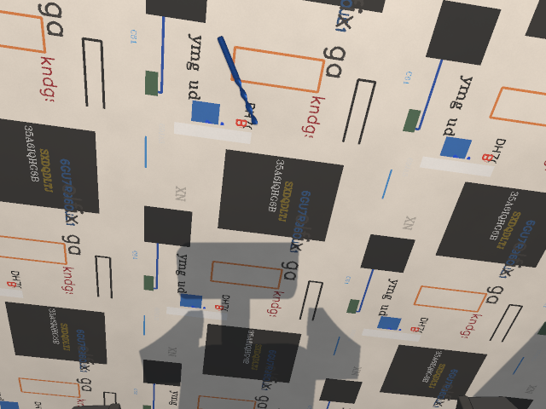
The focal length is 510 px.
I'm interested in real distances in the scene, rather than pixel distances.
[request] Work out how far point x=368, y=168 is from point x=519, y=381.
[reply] Close to 10 inches.
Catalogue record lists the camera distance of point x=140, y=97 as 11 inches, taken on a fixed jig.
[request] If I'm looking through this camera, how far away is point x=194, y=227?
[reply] It's 13 inches away.
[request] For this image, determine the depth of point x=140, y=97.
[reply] It's 11 inches.
